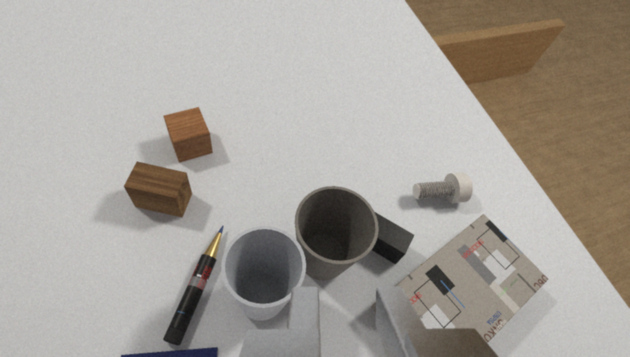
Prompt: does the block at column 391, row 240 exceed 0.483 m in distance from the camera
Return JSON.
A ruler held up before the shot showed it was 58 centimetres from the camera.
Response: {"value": true}

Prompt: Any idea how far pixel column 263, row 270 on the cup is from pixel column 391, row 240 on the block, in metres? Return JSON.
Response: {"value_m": 0.195}

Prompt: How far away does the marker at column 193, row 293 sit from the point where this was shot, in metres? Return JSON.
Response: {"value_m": 0.525}

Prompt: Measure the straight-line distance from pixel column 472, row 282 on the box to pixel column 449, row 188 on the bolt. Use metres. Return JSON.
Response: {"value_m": 0.165}

